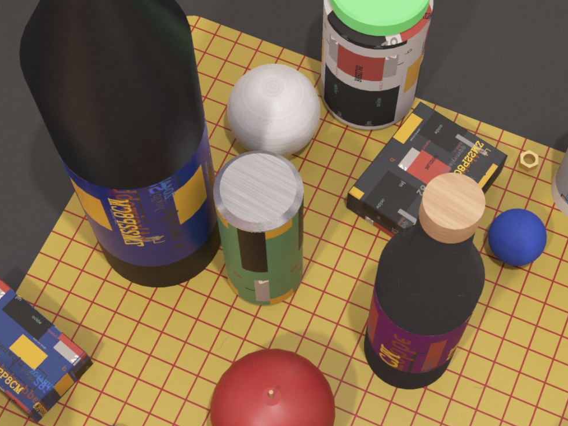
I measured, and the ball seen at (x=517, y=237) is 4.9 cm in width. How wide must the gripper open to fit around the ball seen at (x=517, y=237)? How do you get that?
Physical size ≈ 4.9 cm (as stated)
Answer: 4.9 cm
